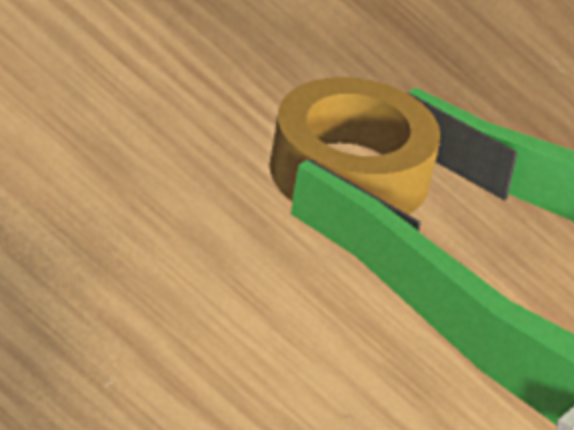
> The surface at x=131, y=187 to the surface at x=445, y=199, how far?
11.7 cm.
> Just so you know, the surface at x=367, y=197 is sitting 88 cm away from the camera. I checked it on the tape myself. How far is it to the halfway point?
44 cm.
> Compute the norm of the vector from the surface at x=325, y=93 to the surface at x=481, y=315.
10.7 cm.
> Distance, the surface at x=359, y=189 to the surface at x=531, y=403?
8.5 cm.
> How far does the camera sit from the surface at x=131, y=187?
108.7 cm.
